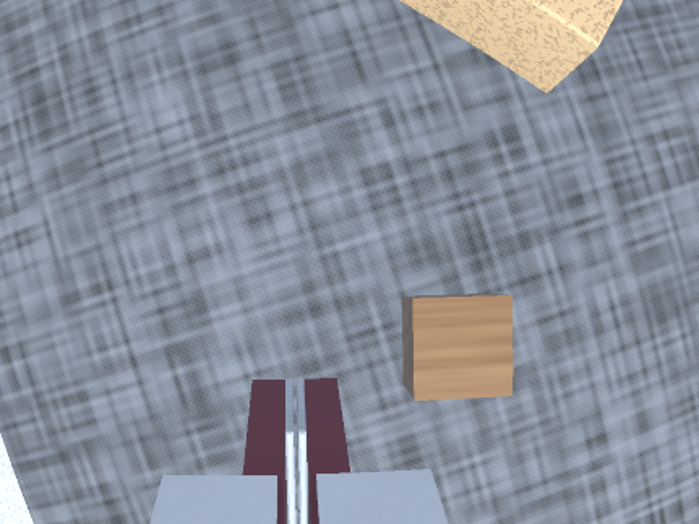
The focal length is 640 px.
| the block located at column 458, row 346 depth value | 15 centimetres |
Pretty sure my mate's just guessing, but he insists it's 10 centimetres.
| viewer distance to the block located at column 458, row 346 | 15 centimetres |
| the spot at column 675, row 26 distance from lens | 17 centimetres |
